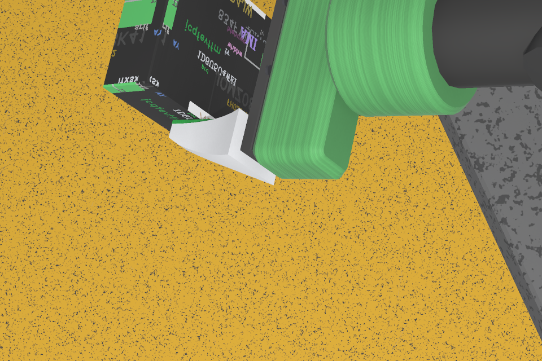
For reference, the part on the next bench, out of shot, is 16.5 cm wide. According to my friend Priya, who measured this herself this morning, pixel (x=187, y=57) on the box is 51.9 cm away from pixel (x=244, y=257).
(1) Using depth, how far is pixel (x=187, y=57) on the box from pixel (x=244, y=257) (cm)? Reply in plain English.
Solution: It comes to 51.9 cm.
